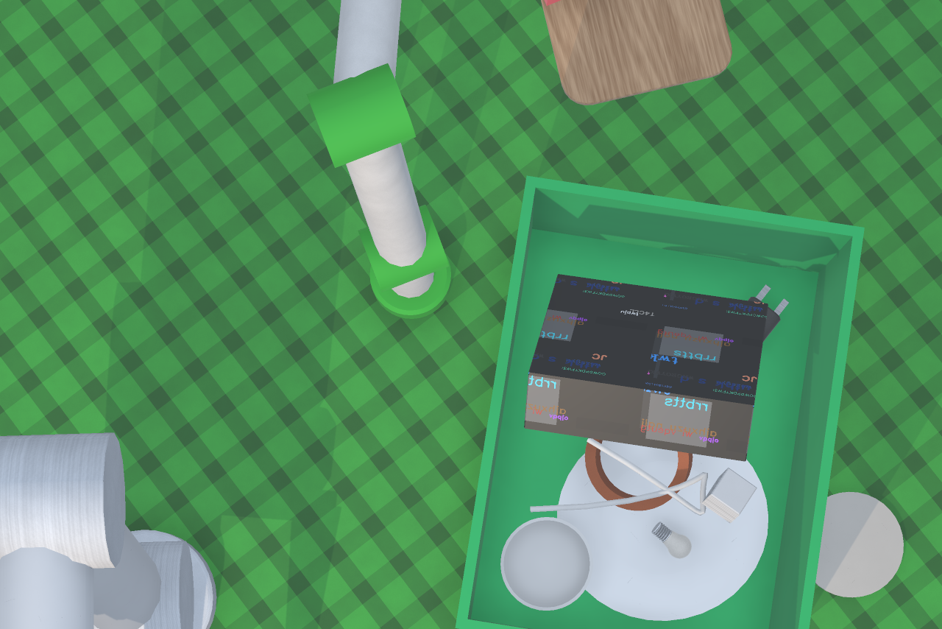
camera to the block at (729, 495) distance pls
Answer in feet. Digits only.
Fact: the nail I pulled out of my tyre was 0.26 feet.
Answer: 6.6
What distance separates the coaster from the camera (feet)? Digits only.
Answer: 7.2
